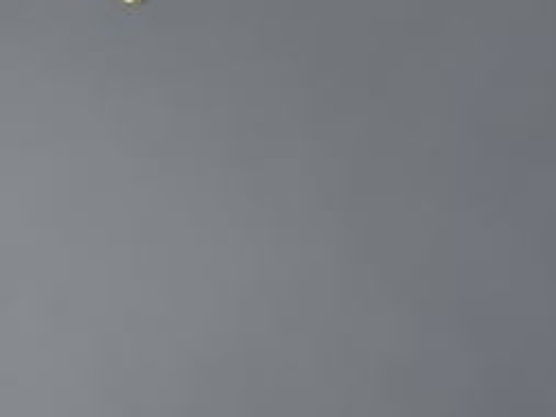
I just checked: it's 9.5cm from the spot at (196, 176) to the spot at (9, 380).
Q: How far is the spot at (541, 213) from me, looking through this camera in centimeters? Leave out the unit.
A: 26.1
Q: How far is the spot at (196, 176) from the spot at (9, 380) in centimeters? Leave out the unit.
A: 9.5
